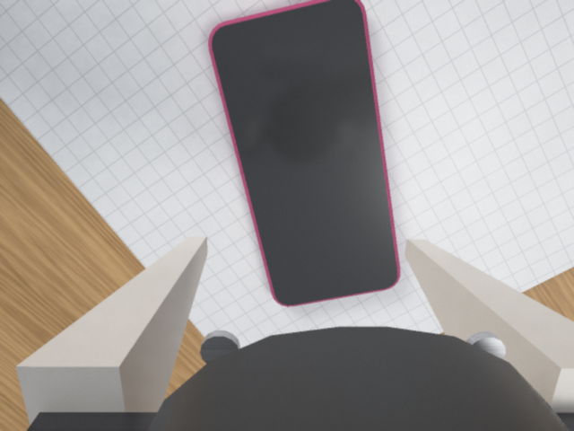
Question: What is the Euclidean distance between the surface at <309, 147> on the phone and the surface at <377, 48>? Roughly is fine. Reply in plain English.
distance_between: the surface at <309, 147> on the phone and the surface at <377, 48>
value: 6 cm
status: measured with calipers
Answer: Straight-line distance, the surface at <309, 147> on the phone to the surface at <377, 48>: 6 cm.

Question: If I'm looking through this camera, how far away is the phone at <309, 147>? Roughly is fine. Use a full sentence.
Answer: The depth of the phone at <309, 147> is 21 cm.

